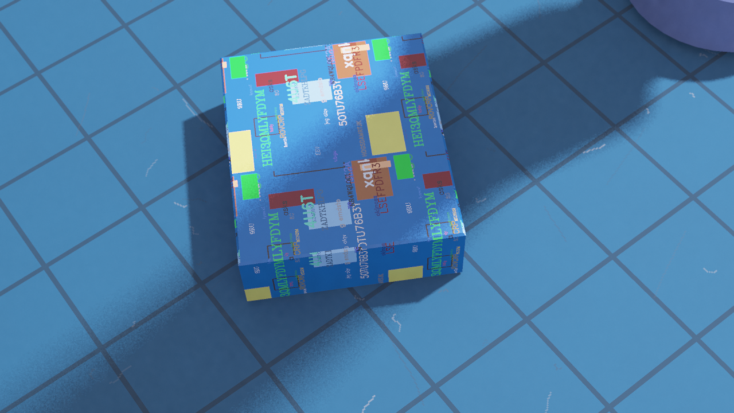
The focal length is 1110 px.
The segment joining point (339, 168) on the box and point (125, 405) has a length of 106 millimetres.
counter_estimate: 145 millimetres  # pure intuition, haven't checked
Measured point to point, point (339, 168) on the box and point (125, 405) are 106 millimetres apart.
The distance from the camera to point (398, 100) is 394 millimetres.
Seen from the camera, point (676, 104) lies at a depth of 423 millimetres.
